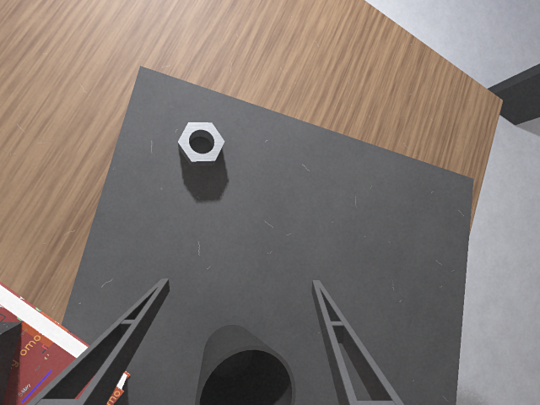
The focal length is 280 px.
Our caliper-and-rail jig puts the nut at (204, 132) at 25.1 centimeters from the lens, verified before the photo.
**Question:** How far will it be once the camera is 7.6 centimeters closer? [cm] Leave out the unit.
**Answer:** 17.5

